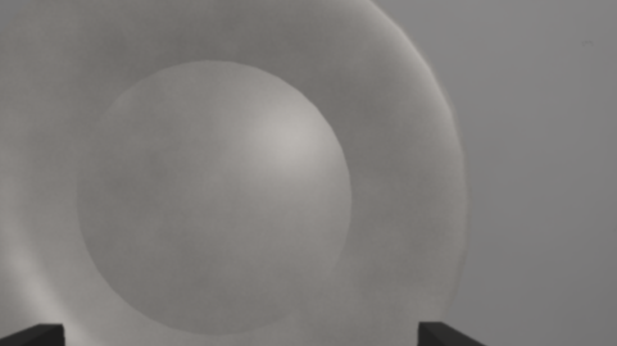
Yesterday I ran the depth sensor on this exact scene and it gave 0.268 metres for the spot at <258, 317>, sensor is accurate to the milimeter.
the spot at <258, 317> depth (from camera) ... 0.268 metres
